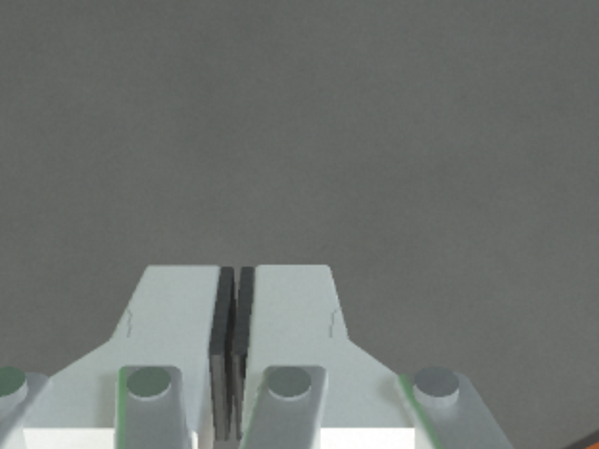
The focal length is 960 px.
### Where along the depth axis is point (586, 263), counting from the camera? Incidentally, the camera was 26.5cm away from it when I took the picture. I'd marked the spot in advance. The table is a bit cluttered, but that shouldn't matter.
26.5cm

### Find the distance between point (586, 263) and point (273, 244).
8.6cm

